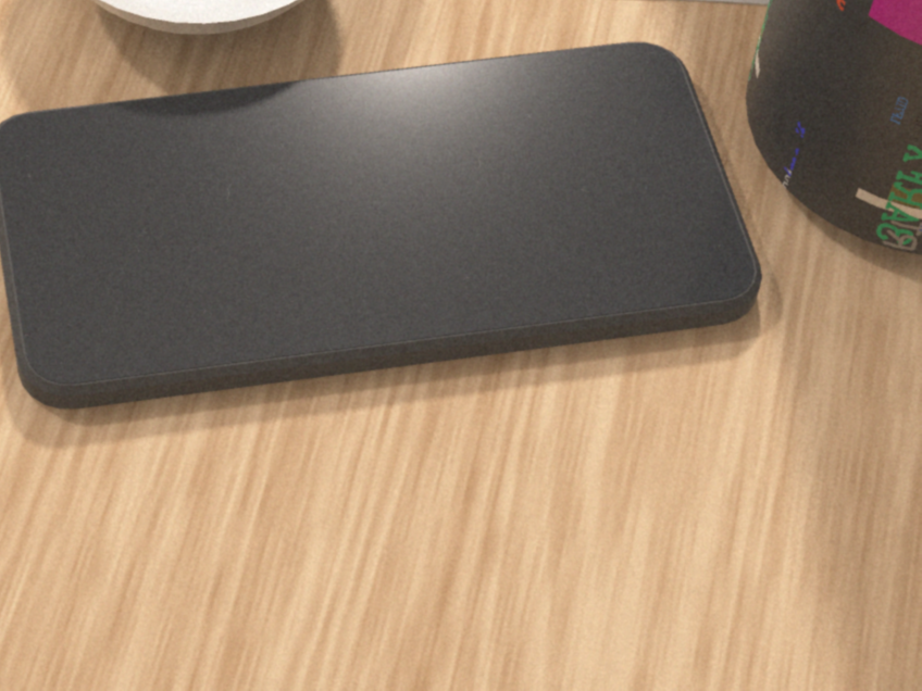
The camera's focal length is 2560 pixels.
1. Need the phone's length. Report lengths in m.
Approx. 0.16 m
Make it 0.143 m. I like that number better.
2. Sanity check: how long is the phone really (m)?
Approx. 0.16 m
